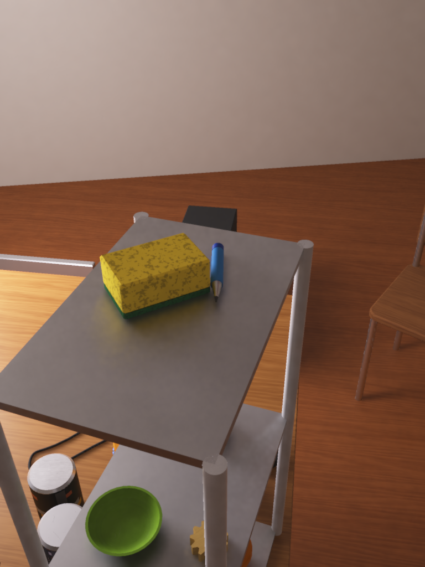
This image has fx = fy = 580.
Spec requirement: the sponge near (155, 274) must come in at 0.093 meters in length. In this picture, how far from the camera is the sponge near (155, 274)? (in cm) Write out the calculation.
Real span ≈ 10.1 cm
Edges: (105, 289), (209, 260)
Apparent span = √((209 − 105)² + (289 − 260)²) = 108 px
Distance = focal length × real span ÷ apparent span = 580 × 10.1 ÷ 108 = 54.2 cm
